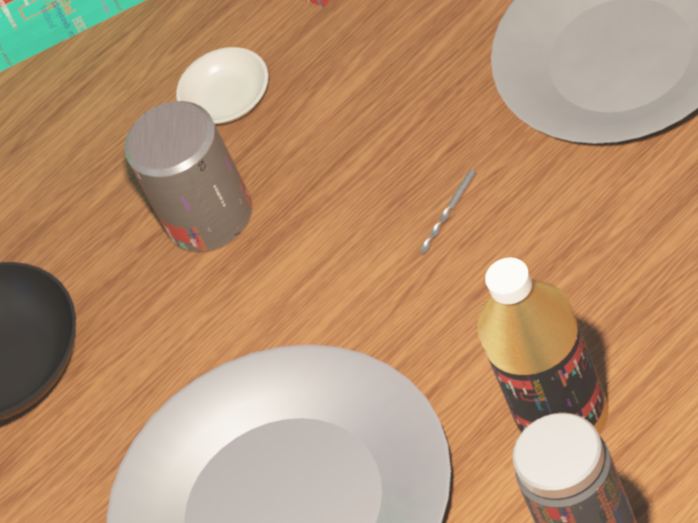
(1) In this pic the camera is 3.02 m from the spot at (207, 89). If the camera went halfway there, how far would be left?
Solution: 1.51 m
